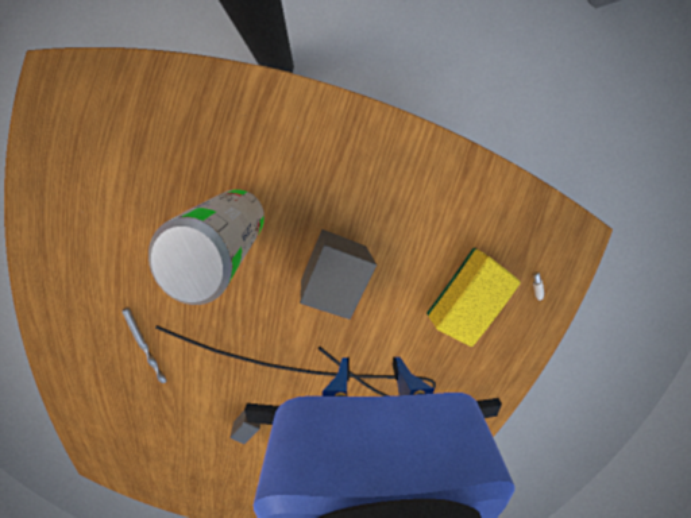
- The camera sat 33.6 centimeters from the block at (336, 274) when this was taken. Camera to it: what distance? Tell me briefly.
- Depth: 33.6 centimeters.
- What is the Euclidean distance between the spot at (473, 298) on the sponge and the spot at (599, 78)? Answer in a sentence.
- It comes to 178.1 centimeters.
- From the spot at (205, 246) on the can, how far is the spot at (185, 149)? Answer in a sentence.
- I get 21.4 centimeters.
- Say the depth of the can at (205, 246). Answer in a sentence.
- The camera is 20.2 centimeters from the can at (205, 246).
